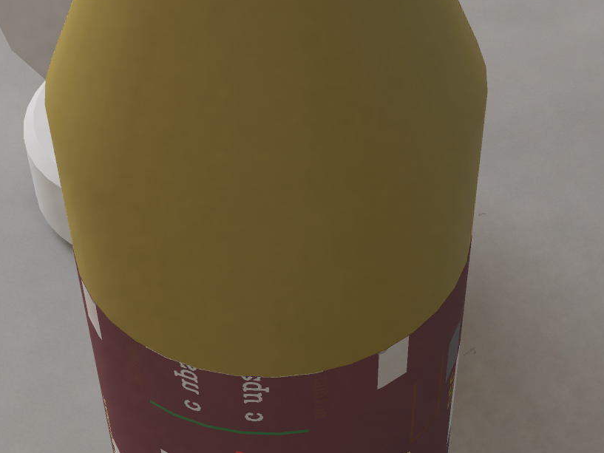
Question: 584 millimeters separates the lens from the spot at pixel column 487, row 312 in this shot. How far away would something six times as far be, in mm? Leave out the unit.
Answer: 3504

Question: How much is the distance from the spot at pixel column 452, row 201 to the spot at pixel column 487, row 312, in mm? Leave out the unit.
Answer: 292

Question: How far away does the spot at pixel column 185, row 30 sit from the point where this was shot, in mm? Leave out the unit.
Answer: 261

